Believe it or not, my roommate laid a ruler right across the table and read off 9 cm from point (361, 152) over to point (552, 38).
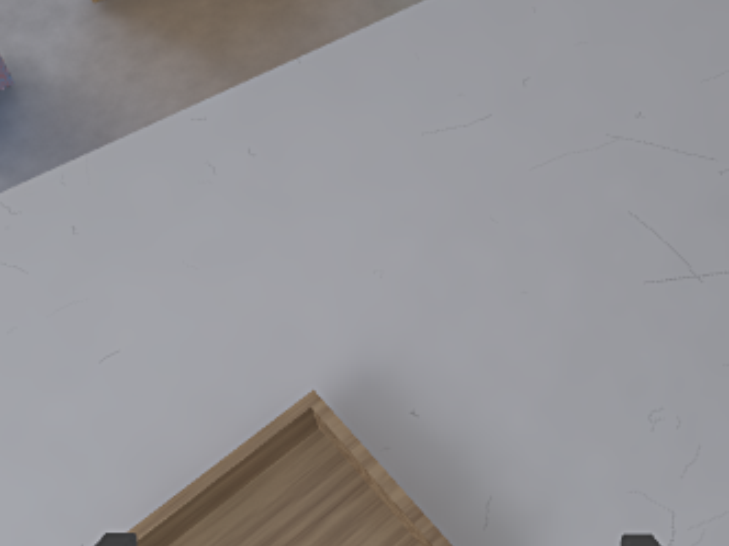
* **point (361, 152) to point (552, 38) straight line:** 9 cm
